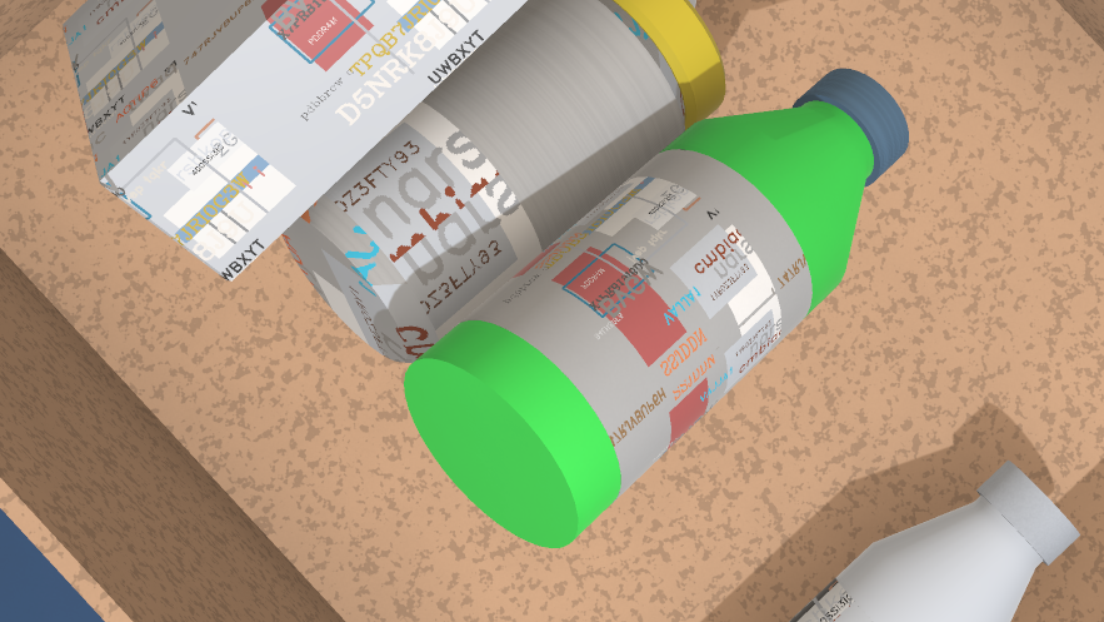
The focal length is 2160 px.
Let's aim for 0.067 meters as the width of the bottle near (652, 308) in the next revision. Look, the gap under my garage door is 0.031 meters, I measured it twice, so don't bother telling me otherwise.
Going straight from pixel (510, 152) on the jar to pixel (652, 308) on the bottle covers 0.058 meters.
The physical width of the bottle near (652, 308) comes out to 0.055 meters.
